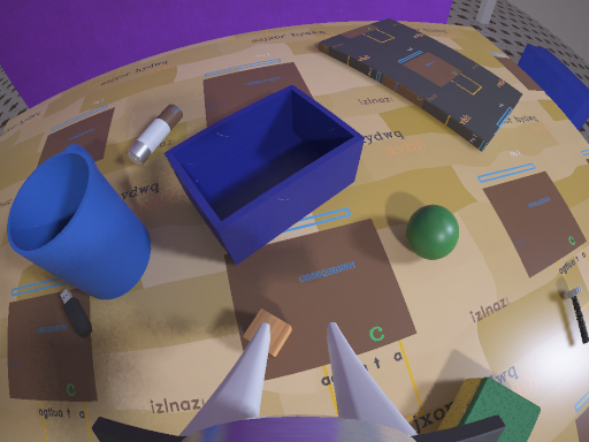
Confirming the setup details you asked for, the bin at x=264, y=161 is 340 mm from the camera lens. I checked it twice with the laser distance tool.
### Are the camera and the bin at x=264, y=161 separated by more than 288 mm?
Yep.

